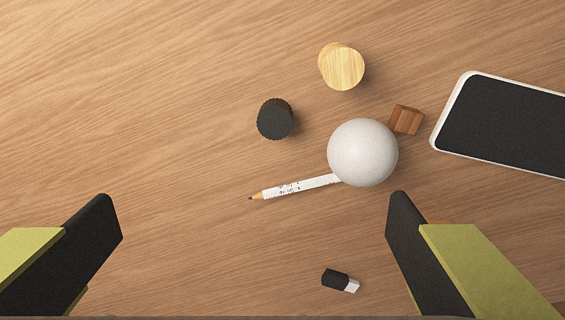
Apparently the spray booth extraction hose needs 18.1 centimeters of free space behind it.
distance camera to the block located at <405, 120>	23.5 centimeters
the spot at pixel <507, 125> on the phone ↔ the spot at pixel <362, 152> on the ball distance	13.9 centimeters
